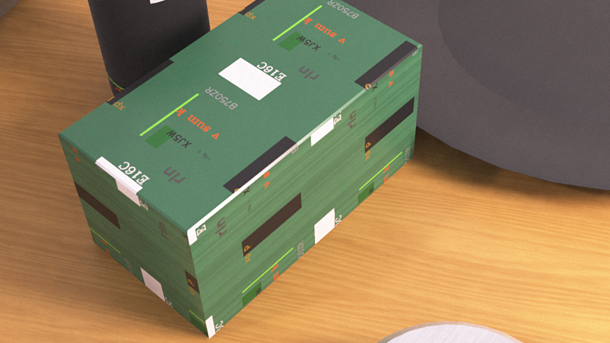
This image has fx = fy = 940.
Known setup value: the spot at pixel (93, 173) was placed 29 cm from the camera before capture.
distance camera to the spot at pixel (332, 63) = 31 cm
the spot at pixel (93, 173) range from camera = 29 cm
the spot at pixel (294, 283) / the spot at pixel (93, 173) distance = 8 cm
